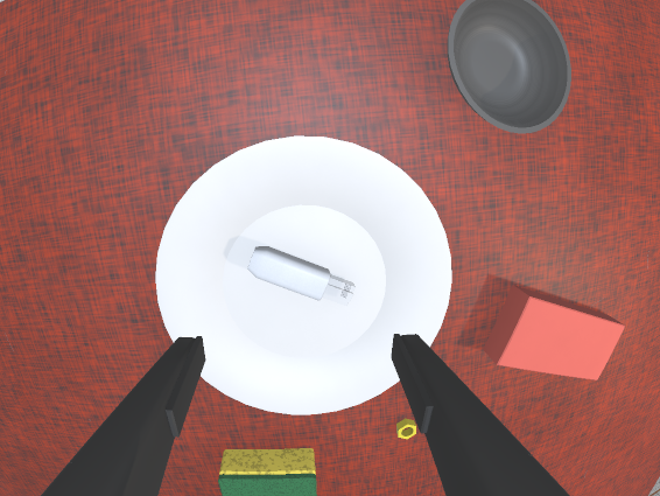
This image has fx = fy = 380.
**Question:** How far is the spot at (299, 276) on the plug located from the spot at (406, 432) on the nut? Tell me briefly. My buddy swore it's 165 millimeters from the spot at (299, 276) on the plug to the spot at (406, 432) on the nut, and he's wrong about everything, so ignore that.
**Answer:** About 146 millimeters.

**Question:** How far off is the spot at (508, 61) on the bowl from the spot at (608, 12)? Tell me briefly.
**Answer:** Close to 112 millimeters.

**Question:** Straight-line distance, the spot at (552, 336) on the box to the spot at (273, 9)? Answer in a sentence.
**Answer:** It's about 253 millimeters.

